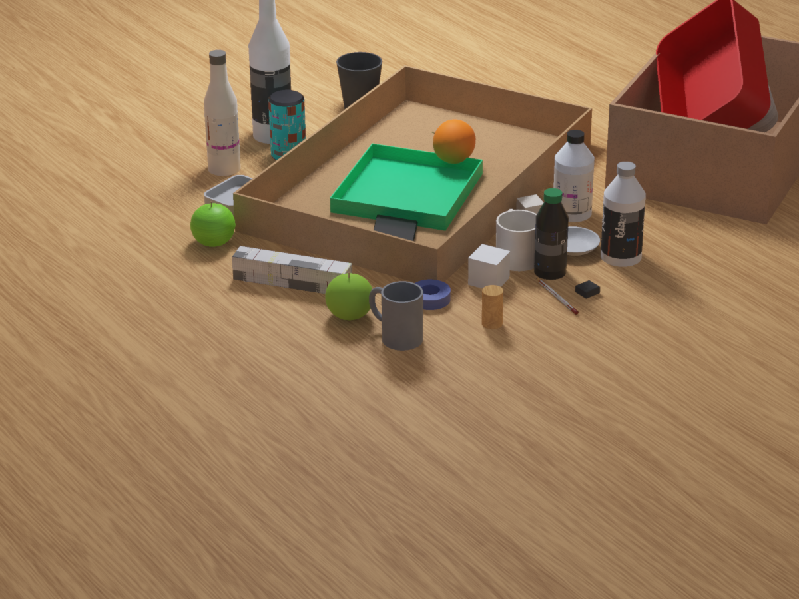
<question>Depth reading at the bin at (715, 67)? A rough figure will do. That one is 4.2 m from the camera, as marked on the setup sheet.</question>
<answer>4.2 m</answer>
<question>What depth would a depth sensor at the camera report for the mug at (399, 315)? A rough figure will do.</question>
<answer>3.6 m</answer>
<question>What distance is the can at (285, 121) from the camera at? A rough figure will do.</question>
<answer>4.2 m</answer>
